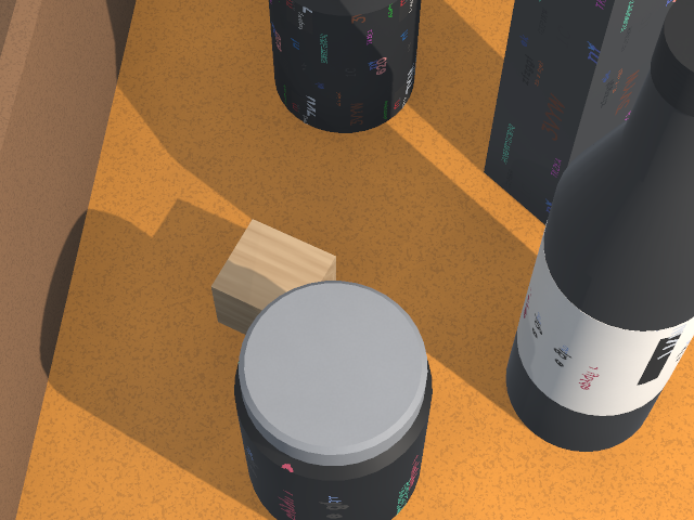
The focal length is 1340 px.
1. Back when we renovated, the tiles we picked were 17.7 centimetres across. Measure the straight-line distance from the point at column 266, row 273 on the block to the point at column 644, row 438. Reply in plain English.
A straight line from the point at column 266, row 273 on the block to the point at column 644, row 438 would be 16.4 centimetres long.
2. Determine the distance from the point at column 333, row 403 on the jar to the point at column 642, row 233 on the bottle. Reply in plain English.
Measured in 3D, the distance from the point at column 333, row 403 on the jar to the point at column 642, row 233 on the bottle is 11.5 centimetres.
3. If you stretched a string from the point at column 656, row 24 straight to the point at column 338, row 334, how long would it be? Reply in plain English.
The segment joining the point at column 656, row 24 and the point at column 338, row 334 has a length of 16.6 centimetres.
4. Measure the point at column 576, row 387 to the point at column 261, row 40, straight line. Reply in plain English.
The 3D distance between the point at column 576, row 387 and the point at column 261, row 40 comes to 24 centimetres.
